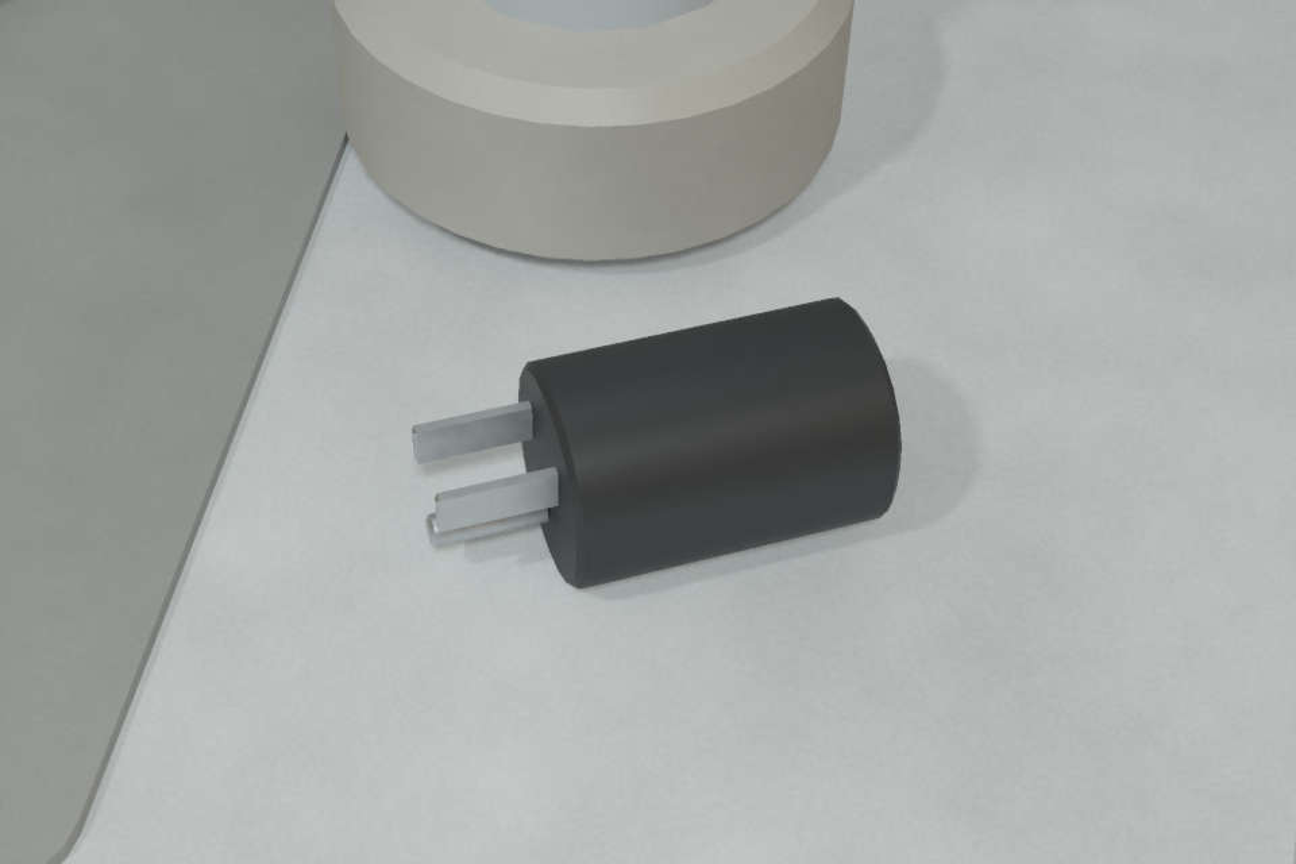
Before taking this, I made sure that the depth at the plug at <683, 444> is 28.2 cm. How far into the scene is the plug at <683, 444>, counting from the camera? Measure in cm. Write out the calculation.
Depth = 28.2 cm (your figure)
No estimate is needed, so the answer is 28.2 cm.
